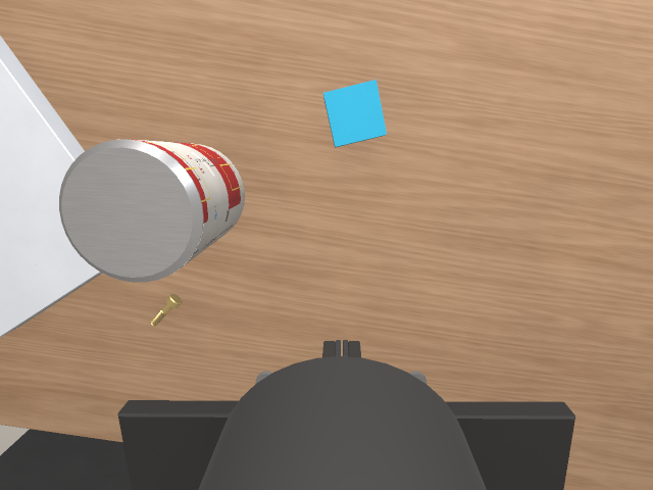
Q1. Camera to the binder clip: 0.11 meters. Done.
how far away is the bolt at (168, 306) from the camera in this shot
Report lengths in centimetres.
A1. I'd estimate 32.1 cm.

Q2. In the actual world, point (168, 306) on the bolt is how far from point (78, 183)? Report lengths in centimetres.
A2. Looks like 14.6 cm.

